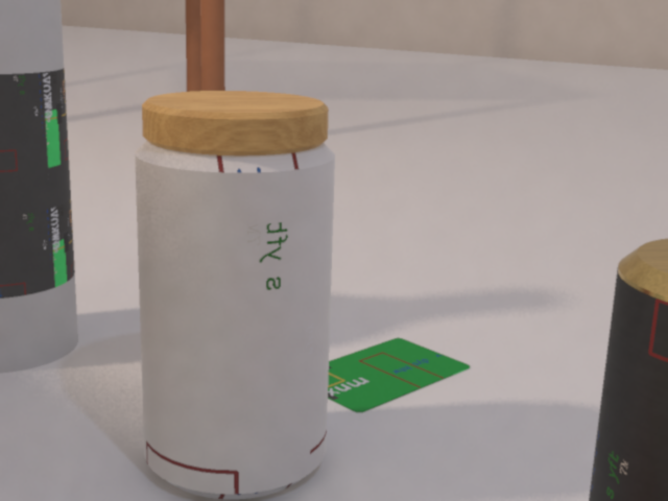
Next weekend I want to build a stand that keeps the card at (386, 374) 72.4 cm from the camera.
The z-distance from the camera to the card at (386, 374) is 47.3 cm.
